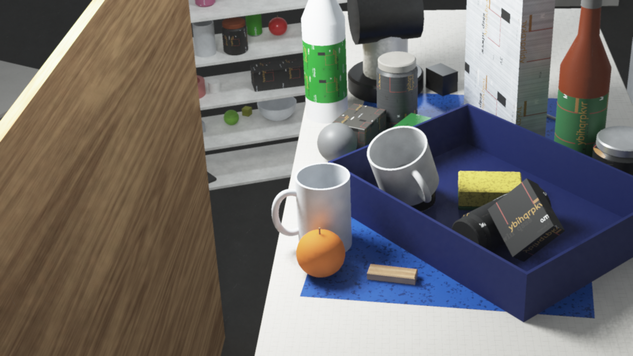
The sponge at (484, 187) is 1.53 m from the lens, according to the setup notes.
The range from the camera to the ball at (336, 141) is 1.65 m.
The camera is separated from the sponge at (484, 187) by 1.53 m.
